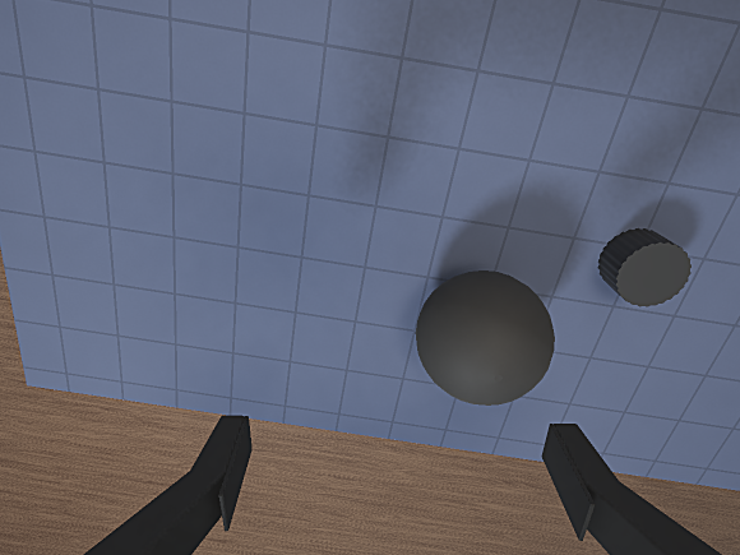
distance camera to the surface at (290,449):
116.2 centimetres
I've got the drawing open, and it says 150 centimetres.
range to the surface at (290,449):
150 centimetres
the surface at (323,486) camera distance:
157 centimetres
